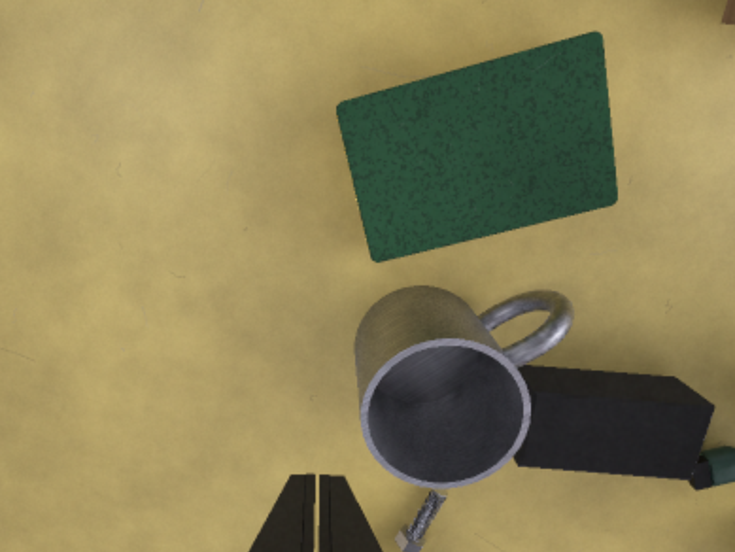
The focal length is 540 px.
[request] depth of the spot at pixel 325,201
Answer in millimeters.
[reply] 279 mm
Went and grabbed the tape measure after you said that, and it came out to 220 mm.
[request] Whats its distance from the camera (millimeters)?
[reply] 220 mm
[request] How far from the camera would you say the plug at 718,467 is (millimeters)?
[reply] 250 mm
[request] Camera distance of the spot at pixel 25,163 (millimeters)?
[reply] 208 mm
